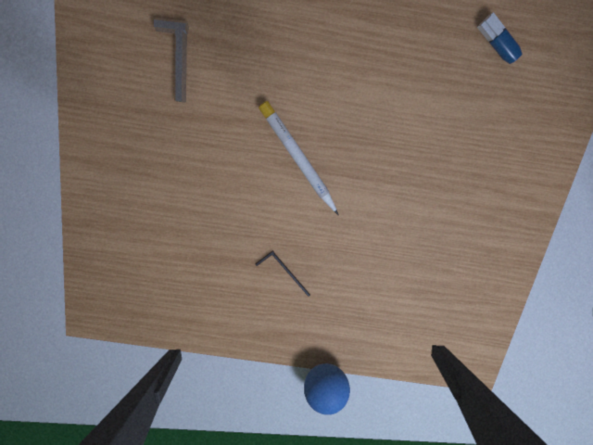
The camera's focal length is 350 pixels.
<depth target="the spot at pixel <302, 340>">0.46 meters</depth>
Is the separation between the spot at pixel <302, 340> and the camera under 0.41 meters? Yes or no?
No
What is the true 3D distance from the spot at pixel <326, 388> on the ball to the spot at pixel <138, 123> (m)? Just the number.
0.37
